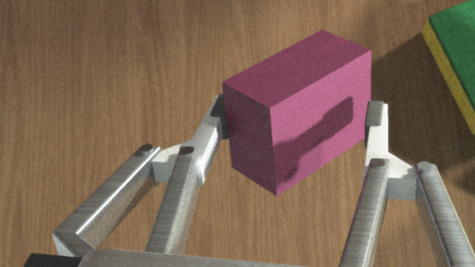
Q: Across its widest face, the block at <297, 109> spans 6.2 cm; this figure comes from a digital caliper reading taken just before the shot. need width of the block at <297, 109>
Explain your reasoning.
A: Actual span ≈ 6.2 cm (as stated)
There's nothing to calculate: the width is 6.2 cm.
